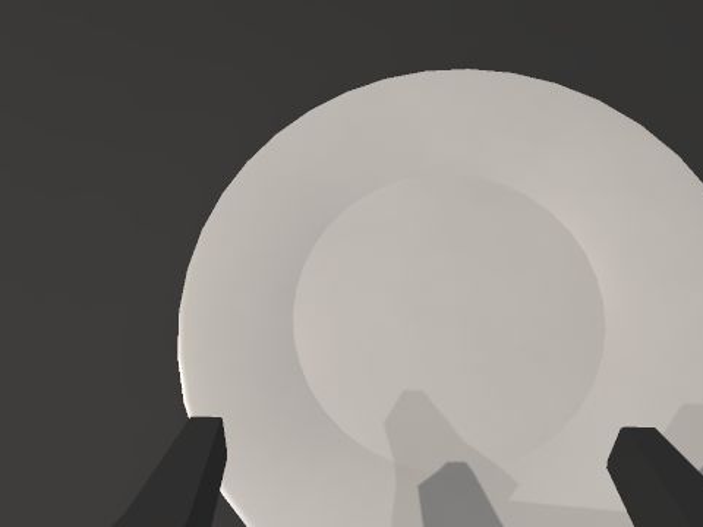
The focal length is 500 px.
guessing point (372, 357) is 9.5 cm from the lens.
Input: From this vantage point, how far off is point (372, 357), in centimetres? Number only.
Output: 19.9
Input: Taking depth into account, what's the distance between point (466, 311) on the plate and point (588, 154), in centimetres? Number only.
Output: 8
